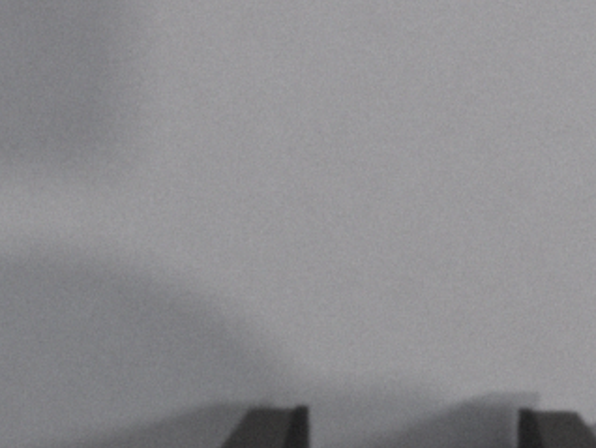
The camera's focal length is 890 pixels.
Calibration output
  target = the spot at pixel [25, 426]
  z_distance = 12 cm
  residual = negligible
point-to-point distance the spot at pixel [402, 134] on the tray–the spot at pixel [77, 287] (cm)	4
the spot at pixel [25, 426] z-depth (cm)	12
